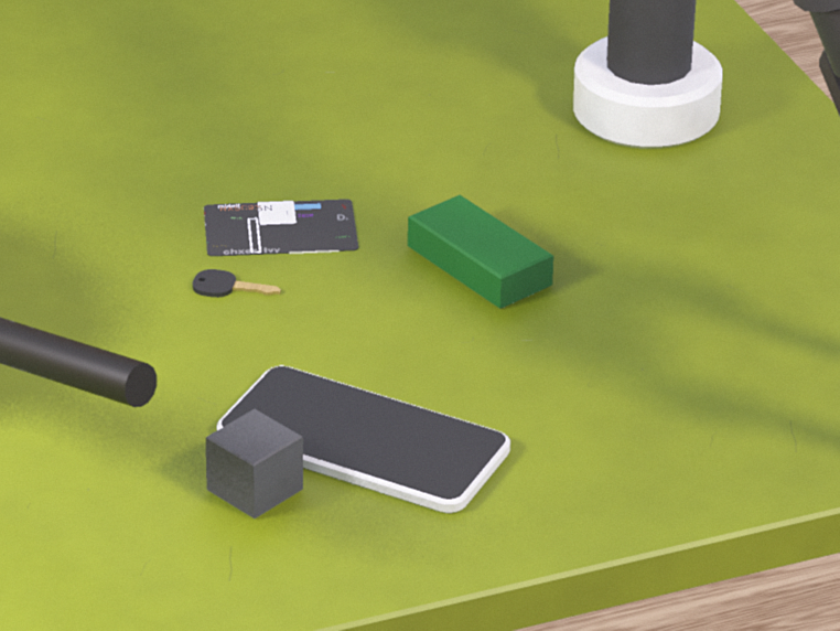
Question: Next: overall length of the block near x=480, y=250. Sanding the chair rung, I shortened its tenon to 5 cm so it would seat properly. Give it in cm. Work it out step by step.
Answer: Depth ≈ 189.7 cm
Opposite edges: (421, 212), (539, 290)
Apparent size = √((539 - 421)² + (290 - 212)²) = 141 px
Focal length ≈ 3390 px
Physical size = depth · apparent size / focal length = 189.7 · 141 / 3390 = 7.9 cm
